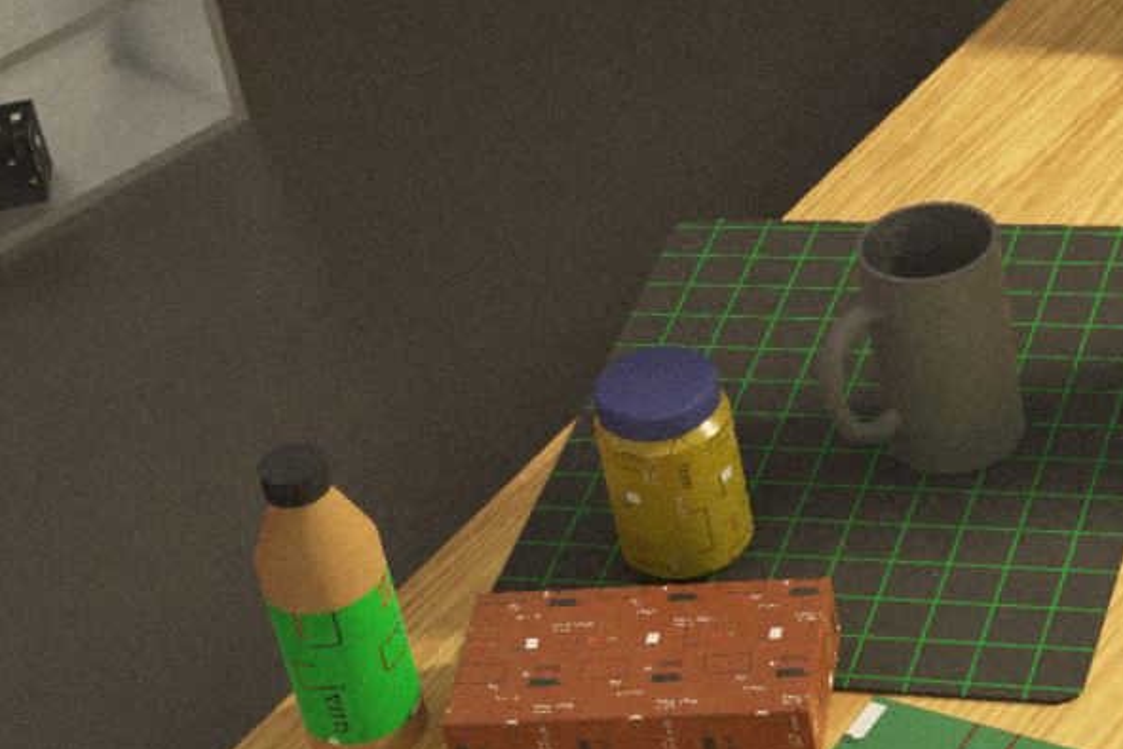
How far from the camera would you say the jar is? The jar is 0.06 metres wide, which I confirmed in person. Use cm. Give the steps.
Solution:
True size ≈ 6.0 cm (from the question)
Edges: (606, 476), (738, 449)
Apparent size = √((738 - 606)² + (476 - 449)²) = 135 px
Focal length ≈ 3540 px
Distance = focal length × true size / apparent size = 3540 × 6.0 / 135 = 157.3 cm
